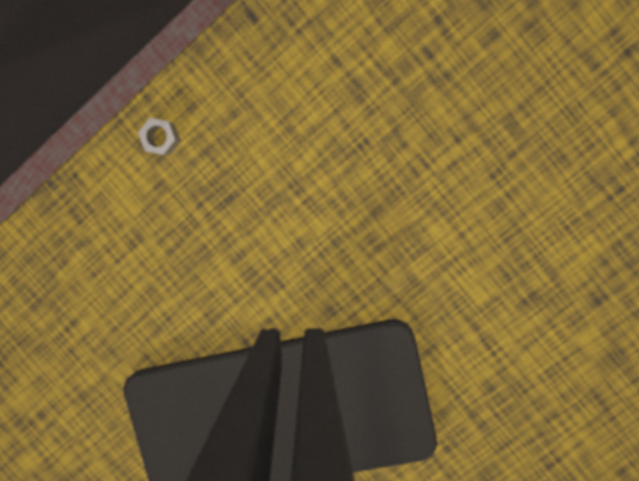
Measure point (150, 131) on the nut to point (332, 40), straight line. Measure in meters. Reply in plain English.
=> Looks like 0.1 meters.
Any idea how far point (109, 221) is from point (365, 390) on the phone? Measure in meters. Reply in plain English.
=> Just about 0.158 meters.
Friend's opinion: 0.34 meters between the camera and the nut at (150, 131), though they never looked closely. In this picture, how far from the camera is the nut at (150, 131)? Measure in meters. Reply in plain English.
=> The camera is 0.218 meters from the nut at (150, 131).
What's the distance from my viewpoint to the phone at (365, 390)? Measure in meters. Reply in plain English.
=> Close to 0.224 meters.
